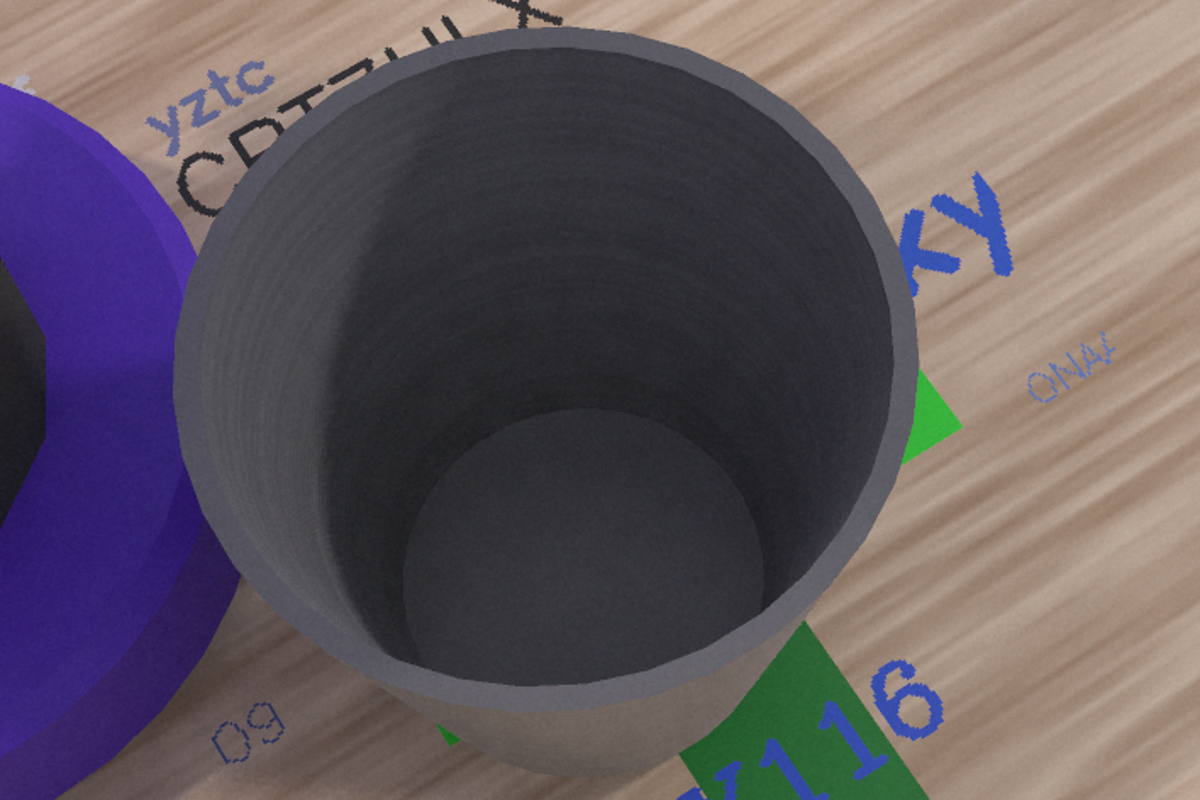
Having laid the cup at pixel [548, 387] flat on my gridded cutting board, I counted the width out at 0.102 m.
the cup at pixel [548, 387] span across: 0.102 m
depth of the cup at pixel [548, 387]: 0.405 m
